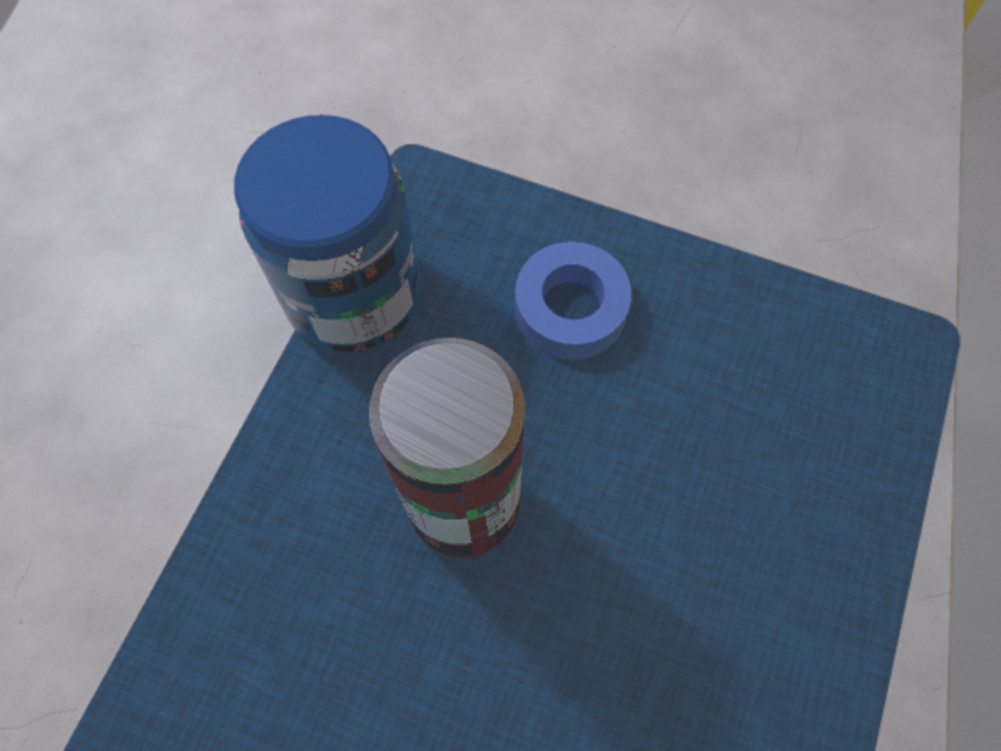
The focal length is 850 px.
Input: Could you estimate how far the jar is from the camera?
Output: 13.7 in.
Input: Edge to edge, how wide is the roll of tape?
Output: 2.3 in.
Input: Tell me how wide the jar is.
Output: 2.7 in.
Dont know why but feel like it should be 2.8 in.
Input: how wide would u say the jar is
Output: 2.7 in.
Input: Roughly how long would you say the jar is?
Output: 4.6 in.
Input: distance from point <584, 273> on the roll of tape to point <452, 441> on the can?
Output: 7.5 in.
